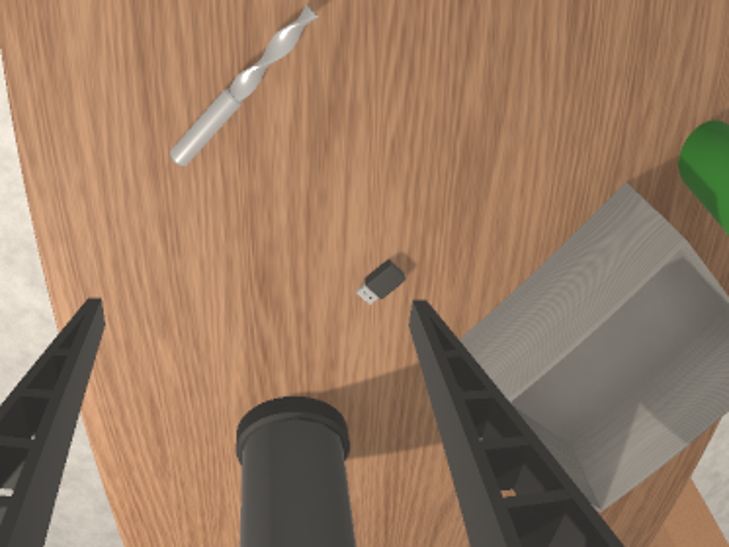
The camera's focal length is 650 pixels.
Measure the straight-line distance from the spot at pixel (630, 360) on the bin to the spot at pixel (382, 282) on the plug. About 245 mm
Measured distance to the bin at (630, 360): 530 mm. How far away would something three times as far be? 1590 mm
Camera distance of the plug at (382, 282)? About 437 mm
